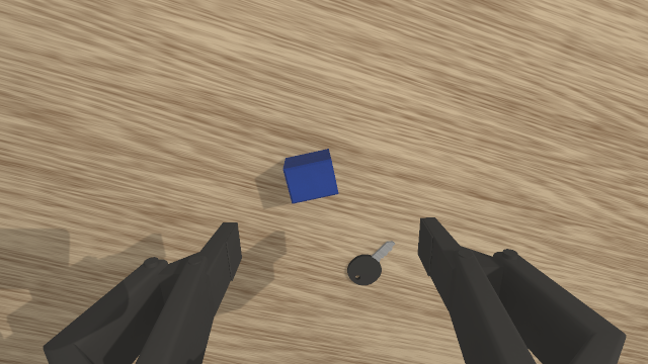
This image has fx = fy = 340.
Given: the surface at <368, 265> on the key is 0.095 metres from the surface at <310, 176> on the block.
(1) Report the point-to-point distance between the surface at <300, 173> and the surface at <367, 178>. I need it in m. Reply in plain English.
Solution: Straight line: 0.056 metres.
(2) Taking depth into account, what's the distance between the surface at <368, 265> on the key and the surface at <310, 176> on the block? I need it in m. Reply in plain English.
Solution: It's 0.095 metres, as stated.
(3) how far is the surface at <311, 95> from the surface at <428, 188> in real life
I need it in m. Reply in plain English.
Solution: It comes to 0.106 metres.
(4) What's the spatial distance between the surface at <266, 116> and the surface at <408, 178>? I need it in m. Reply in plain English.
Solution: Straight line: 0.107 metres.
